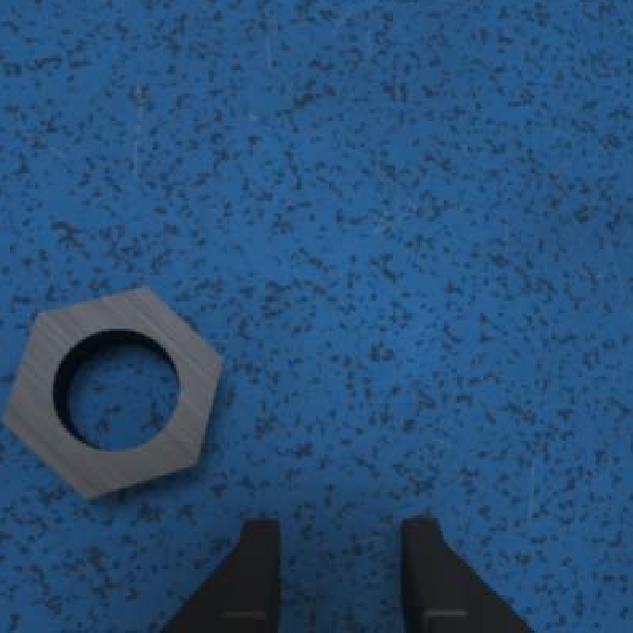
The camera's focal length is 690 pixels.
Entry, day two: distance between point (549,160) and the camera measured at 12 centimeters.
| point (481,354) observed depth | 11 centimeters |
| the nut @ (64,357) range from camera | 8.6 centimeters |
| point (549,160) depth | 12 centimeters |
